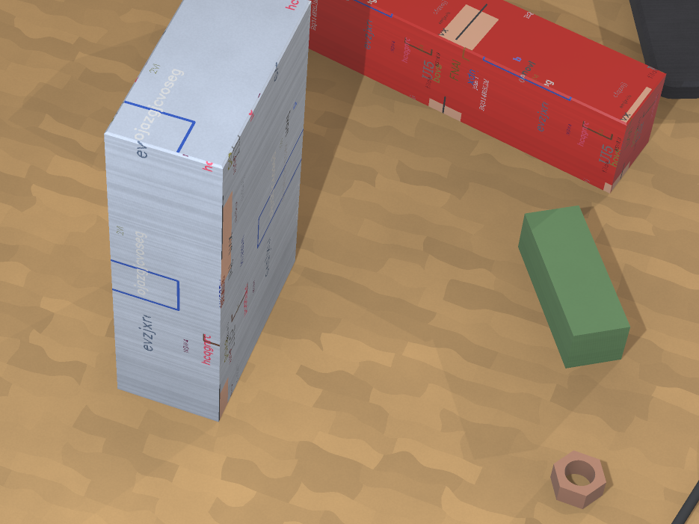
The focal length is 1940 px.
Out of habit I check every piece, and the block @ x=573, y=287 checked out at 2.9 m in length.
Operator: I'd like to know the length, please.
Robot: That 2.9 m doesn't fit this picture. I'd estimate 2.9 in.
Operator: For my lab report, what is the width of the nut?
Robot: 0.9 in.
